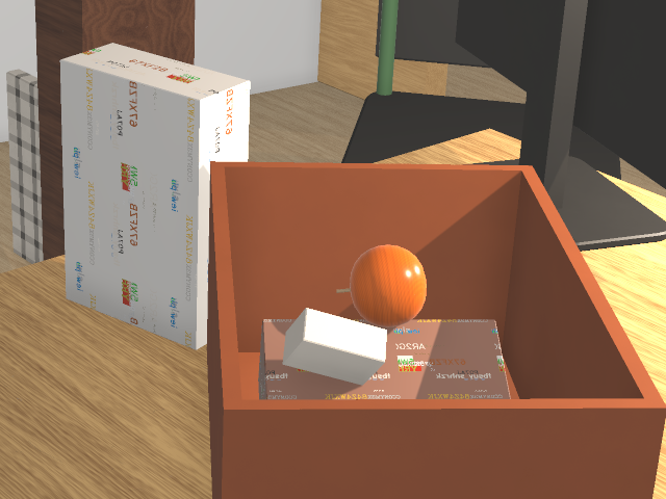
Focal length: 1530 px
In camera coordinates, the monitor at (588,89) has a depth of 1504 mm.
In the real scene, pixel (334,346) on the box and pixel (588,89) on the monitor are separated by 563 mm, point to point.
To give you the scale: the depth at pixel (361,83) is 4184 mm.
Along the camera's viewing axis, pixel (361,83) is 4184 mm out.
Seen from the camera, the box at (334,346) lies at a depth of 1086 mm.
